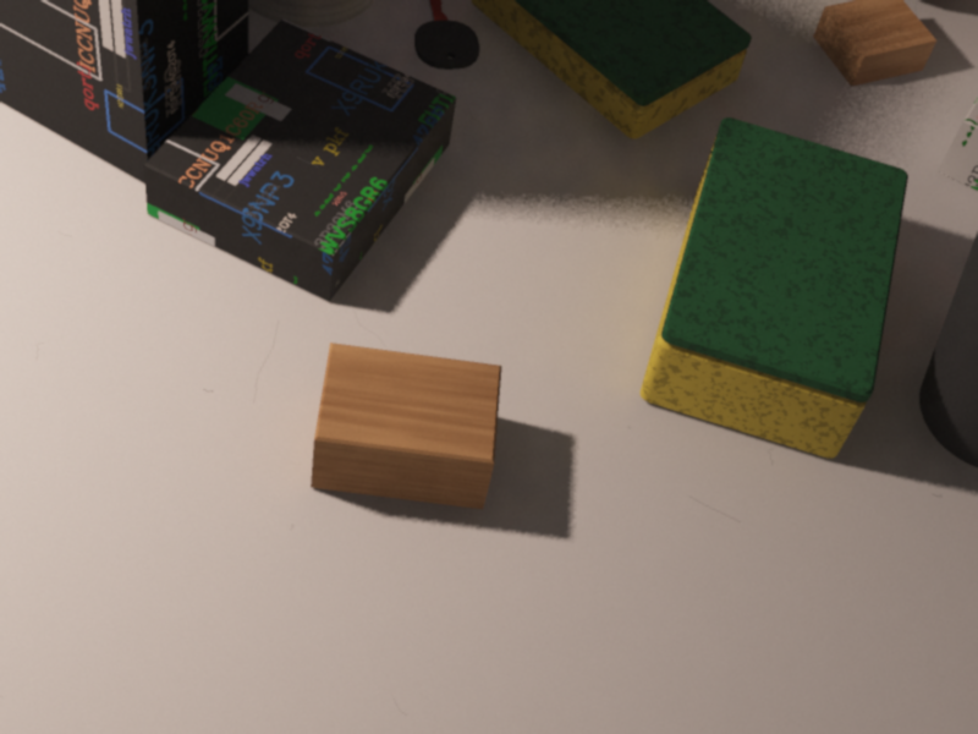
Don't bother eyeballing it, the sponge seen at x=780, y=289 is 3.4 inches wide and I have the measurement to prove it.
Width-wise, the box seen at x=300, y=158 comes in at 3.8 inches.
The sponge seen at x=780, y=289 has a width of 3.4 inches.
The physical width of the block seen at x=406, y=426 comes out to 2.6 inches.
